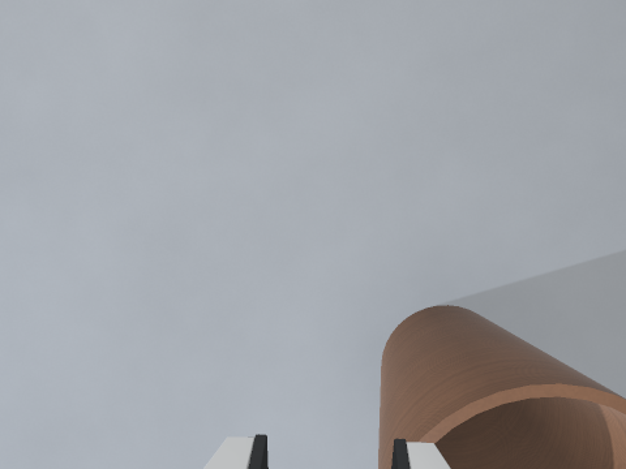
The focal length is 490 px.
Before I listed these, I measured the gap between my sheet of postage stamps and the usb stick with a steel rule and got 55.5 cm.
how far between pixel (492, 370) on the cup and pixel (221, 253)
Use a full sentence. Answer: The 3D distance between pixel (492, 370) on the cup and pixel (221, 253) comes to 12.1 cm.
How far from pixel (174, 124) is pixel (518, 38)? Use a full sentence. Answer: The distance from pixel (518, 38) to pixel (174, 124) is 13.9 cm.
